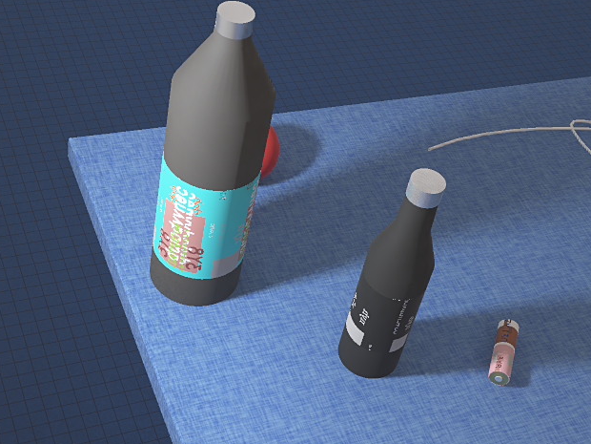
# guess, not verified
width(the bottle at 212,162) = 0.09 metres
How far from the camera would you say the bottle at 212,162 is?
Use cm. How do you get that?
Real span ≈ 8.4 cm
Endpoints: (164, 147), (262, 159)
Span in the image = √((262 − 164)² + (159 − 147)²) = 99 px
Focal length ≈ 1090 px
Depth = focal length × real span / span in the image = 1090 × 8.4 / 99 = 92.5 cm
